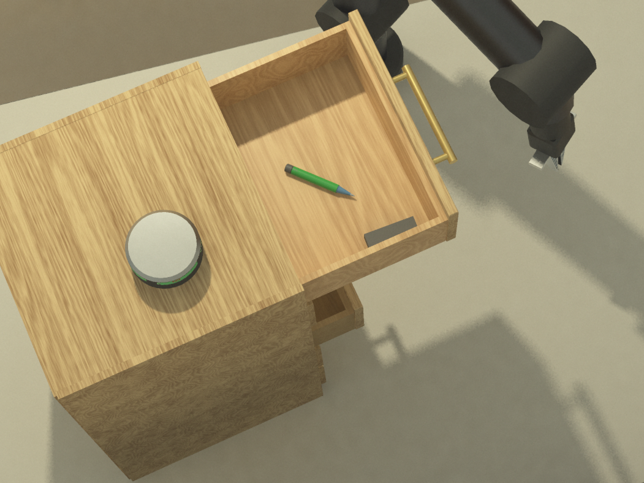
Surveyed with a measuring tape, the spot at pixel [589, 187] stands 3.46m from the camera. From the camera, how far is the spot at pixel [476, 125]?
3.51m.
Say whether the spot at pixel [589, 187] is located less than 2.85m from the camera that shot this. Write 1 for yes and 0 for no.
0
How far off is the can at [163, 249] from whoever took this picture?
2.59m.
